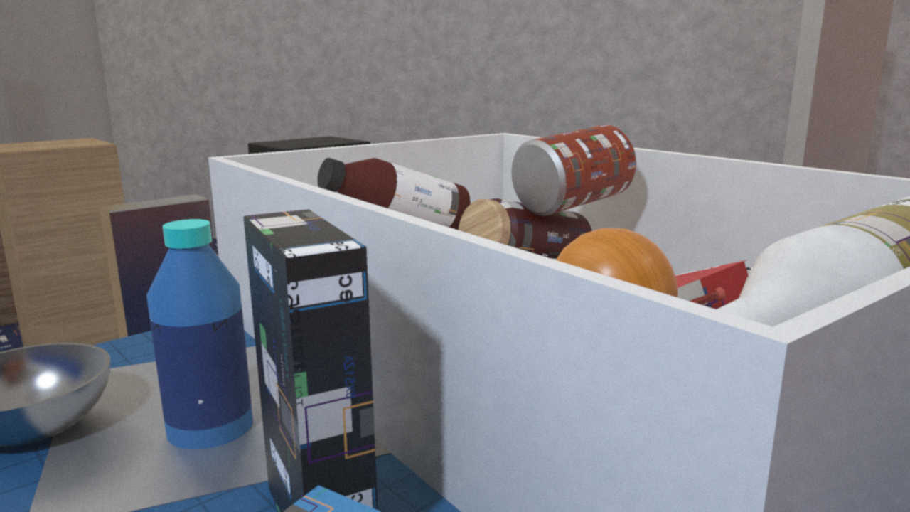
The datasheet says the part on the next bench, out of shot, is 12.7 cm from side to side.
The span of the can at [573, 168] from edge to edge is 7 cm.
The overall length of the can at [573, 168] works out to 12.6 cm.
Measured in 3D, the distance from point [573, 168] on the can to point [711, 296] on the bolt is 18.8 cm.
